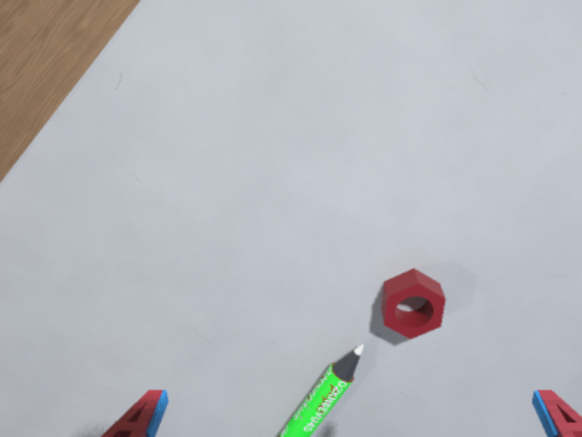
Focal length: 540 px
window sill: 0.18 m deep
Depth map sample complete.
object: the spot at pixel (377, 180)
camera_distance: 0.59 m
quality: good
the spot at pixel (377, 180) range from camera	0.59 m
